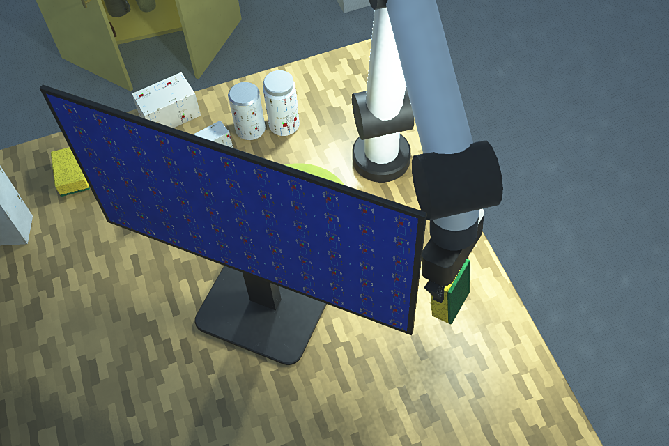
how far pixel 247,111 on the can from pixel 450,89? about 0.654 meters
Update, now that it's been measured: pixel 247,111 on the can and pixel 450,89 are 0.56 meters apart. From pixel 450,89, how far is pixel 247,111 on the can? 0.56 meters
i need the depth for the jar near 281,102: about 1.433 meters
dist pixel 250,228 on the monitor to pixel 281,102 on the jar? about 0.407 meters
